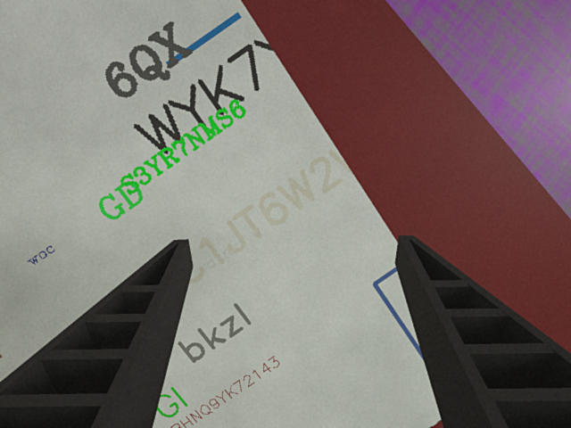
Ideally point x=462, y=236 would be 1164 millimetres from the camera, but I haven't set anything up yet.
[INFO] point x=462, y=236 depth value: 175 millimetres.
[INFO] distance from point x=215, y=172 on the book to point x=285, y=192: 26 millimetres.
